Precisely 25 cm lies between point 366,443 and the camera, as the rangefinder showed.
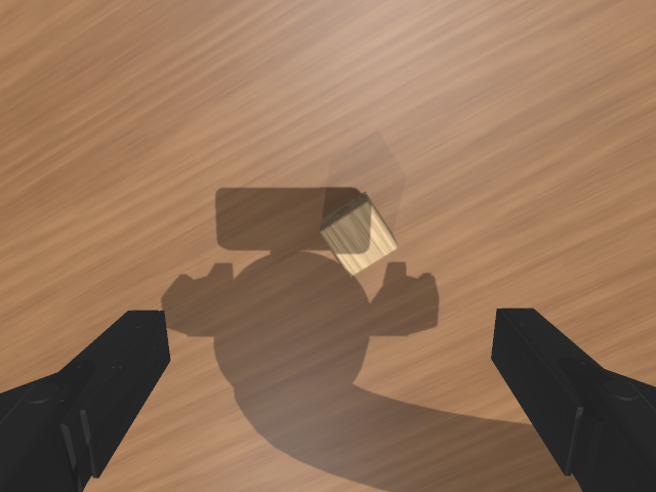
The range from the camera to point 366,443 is 25 cm.
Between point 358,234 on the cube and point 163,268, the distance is 10.1 cm.
